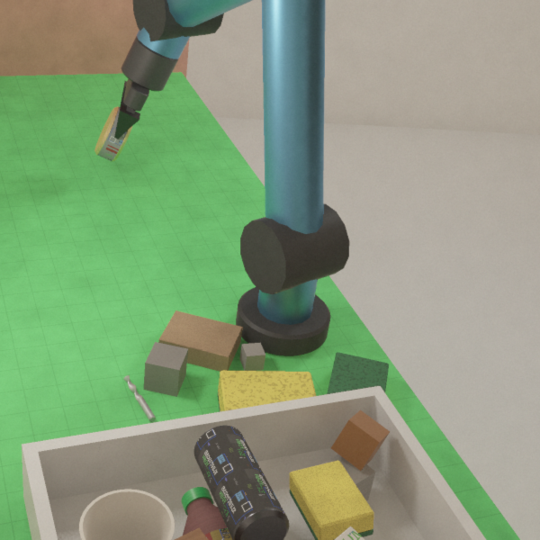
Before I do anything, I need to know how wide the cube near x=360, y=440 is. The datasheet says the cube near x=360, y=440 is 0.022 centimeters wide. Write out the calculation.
0.022 centimeters can't be right, so I'll go by the picture.
Depth ≈ 94.8 cm
Opposite edges: (344, 428), (376, 451)
Size in the image = √((376 - 344)² + (451 - 428)²) = 39 px
Focal length ≈ 900 px
Real size = depth · size in the image / focal length = 94.8 · 39 / 900 = 4.1 cm
